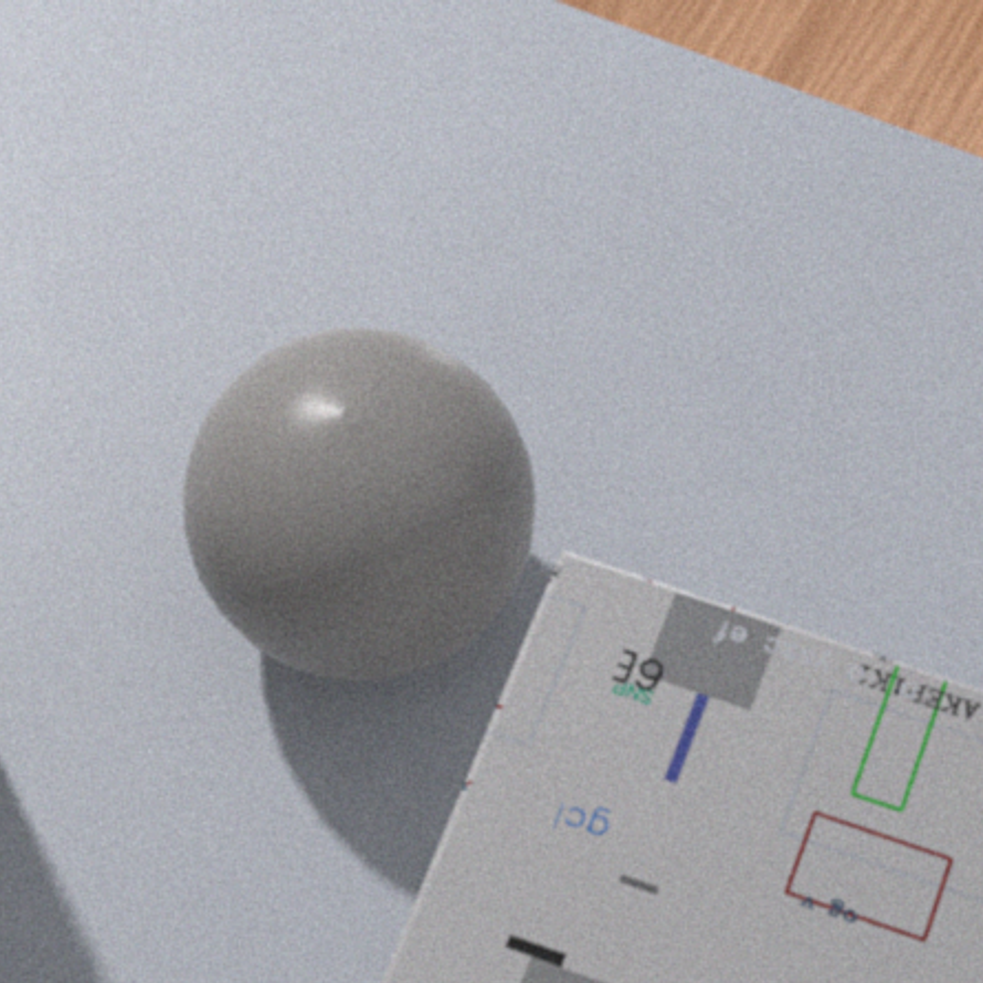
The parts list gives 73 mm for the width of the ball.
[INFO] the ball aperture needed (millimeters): 73
